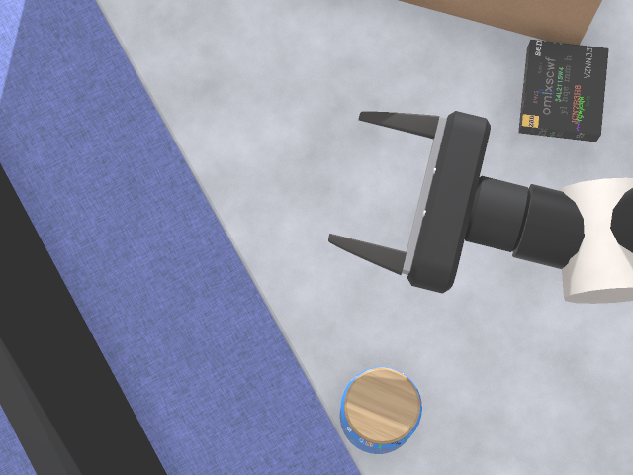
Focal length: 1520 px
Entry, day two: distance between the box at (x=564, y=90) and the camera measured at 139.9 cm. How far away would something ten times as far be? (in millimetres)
13990 mm

